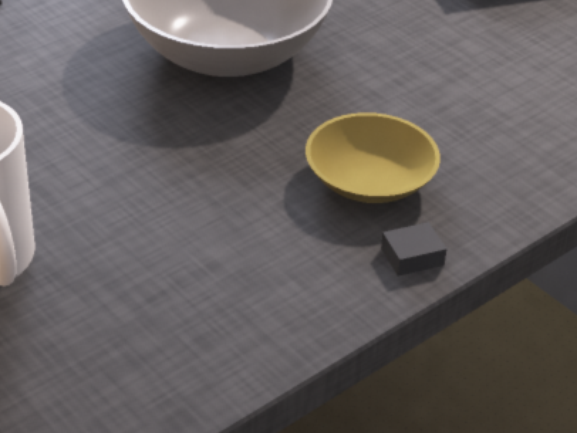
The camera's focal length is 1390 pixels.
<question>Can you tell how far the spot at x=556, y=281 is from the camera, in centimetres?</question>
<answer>189 cm</answer>
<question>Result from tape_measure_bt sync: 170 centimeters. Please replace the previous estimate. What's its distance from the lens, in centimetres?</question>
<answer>170 cm</answer>
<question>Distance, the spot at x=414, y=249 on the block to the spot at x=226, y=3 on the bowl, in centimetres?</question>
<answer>27.5 cm</answer>
